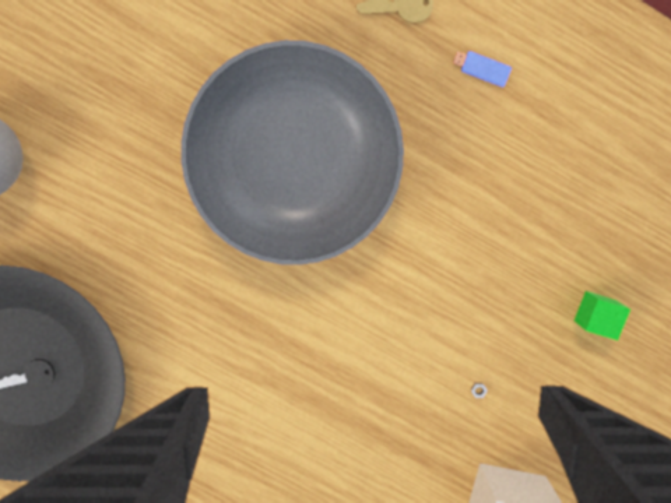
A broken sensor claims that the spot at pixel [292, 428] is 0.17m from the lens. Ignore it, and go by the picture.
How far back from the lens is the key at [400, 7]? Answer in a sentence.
The camera sees the key at [400, 7] at a depth of 0.442m.
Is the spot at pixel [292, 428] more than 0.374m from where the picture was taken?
yes
